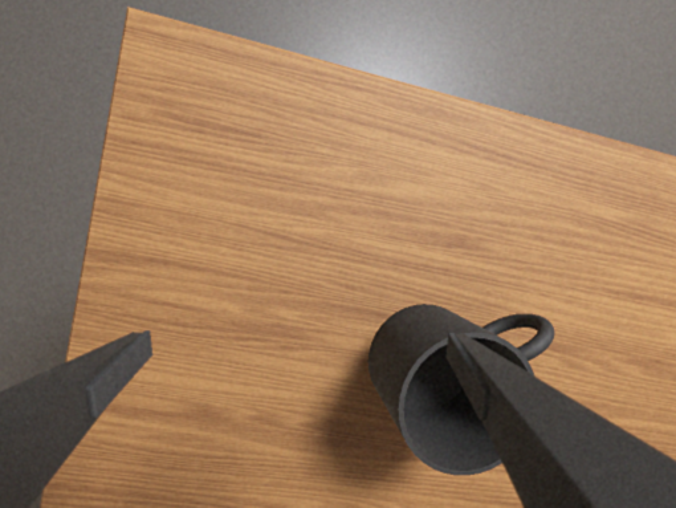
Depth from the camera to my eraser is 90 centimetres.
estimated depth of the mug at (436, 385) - 30.9 centimetres.
